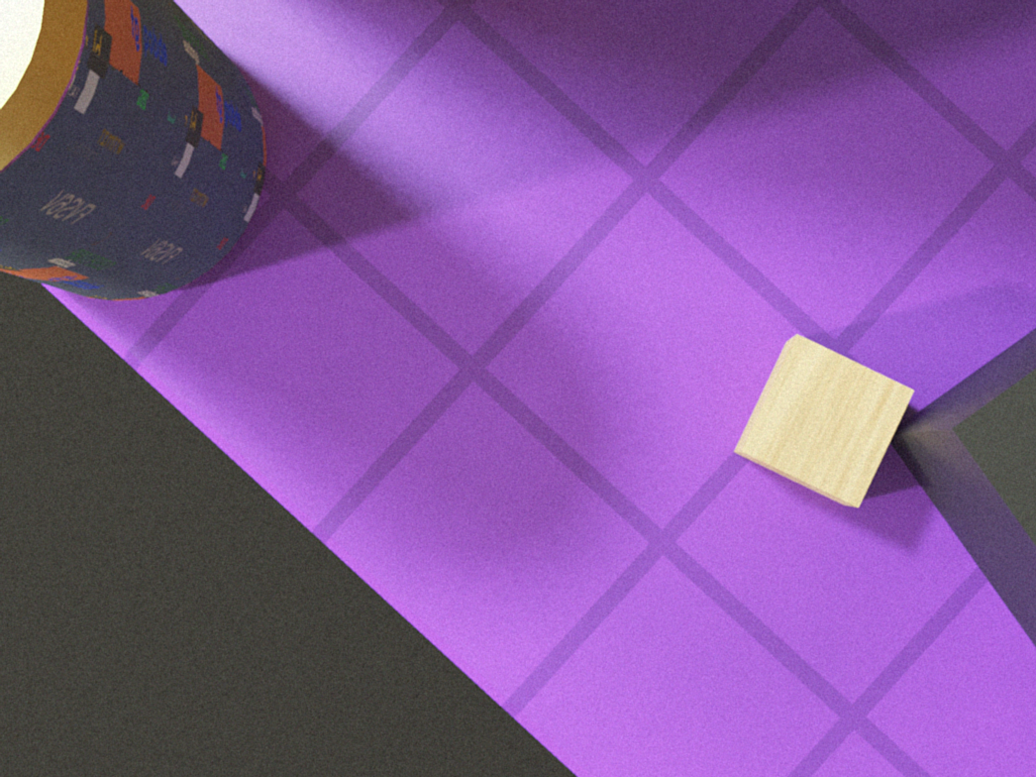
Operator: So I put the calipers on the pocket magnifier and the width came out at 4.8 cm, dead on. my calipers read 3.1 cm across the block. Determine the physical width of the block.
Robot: 3.1 cm
